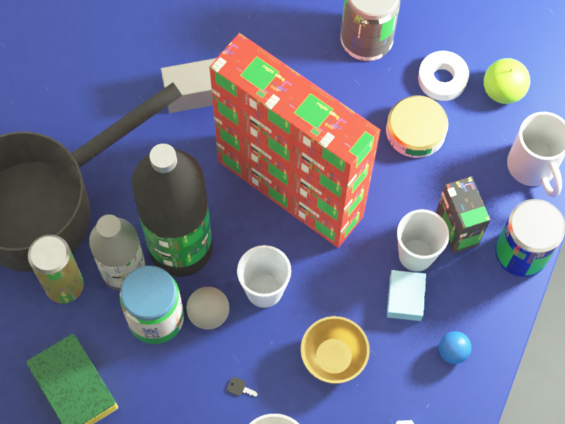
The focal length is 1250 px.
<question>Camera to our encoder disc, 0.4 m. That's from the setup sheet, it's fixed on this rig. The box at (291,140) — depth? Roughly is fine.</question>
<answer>1.5 m.</answer>
